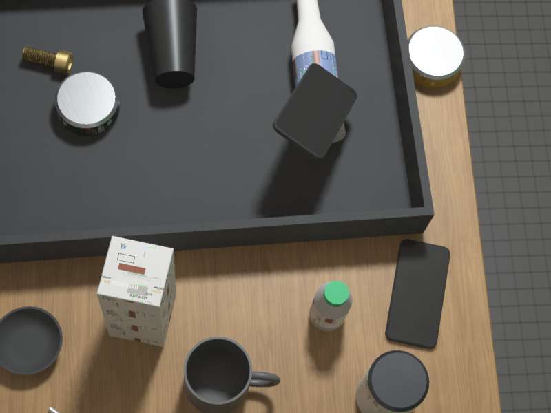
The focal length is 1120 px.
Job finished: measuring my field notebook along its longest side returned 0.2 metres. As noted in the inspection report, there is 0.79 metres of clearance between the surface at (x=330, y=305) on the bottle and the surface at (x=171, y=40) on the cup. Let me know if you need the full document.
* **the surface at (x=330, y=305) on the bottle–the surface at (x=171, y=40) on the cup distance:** 0.79 metres
